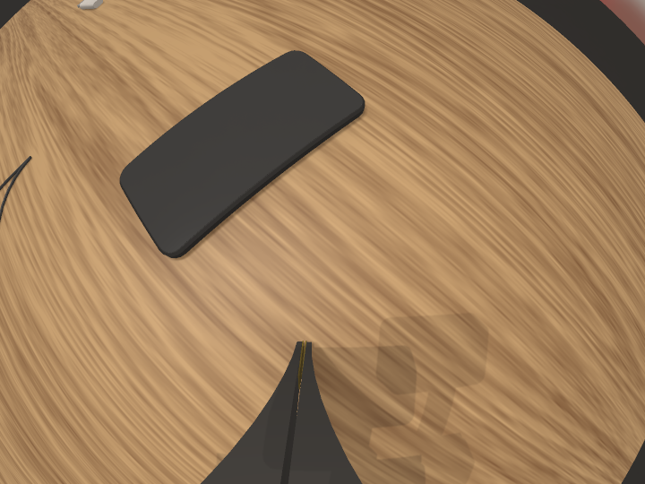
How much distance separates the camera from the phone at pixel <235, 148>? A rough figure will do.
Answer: 16 cm.
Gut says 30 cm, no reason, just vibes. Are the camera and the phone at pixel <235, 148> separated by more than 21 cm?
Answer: No.
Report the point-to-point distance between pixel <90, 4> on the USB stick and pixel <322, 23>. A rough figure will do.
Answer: 31 cm.
